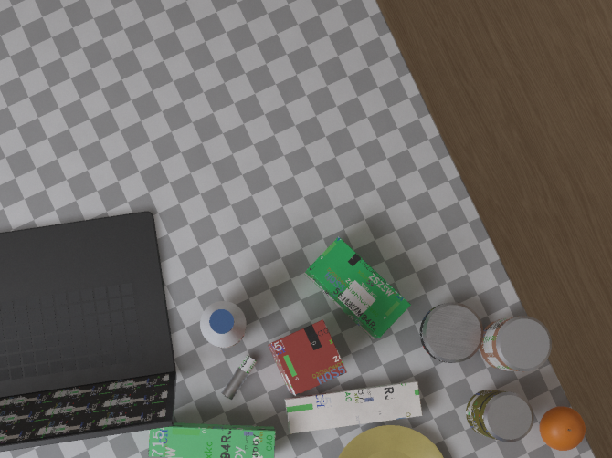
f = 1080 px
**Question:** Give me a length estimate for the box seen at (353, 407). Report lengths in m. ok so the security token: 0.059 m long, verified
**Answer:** 0.19

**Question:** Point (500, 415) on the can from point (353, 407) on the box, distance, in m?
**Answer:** 0.2

